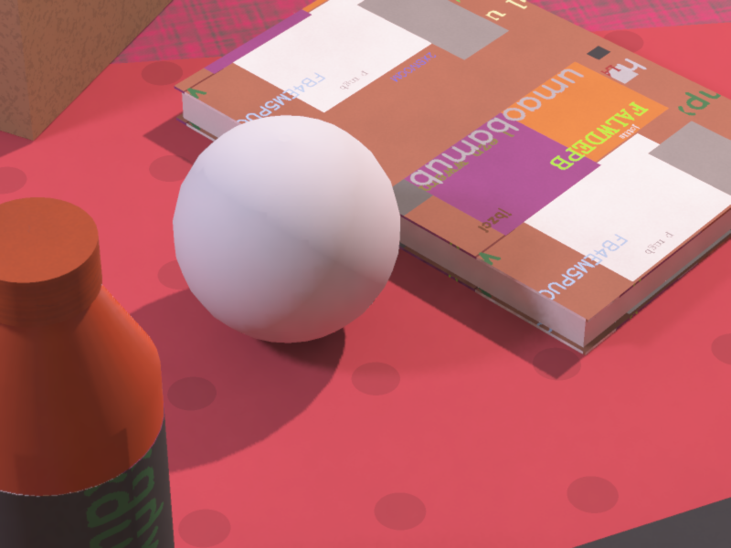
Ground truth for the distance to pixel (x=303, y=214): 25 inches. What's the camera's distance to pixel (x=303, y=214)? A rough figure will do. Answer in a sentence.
No need to estimate: it's 25 inches.
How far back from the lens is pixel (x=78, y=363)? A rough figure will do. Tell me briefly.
20 inches.
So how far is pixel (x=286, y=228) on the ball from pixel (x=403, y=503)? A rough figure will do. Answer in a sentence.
It comes to 3 inches.
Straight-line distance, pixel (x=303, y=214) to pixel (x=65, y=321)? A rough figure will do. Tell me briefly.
5 inches
